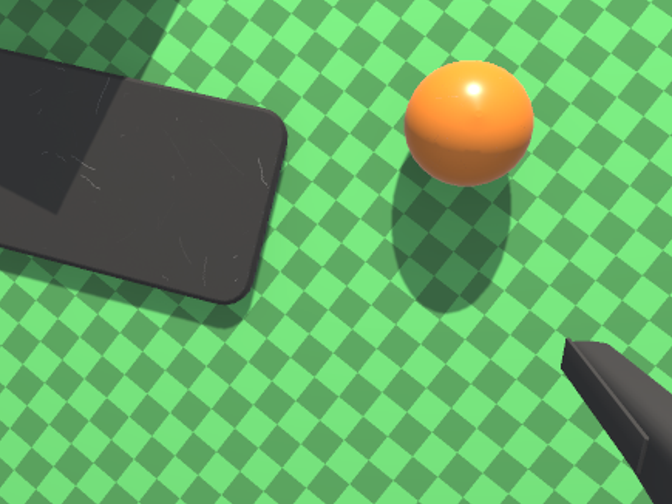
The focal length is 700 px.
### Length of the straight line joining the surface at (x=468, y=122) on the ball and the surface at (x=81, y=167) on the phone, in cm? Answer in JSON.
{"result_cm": 14.4}

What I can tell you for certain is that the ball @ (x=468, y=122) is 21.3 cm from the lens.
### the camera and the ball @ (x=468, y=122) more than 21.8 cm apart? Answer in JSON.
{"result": false}

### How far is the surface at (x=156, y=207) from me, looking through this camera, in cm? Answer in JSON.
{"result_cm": 24.9}

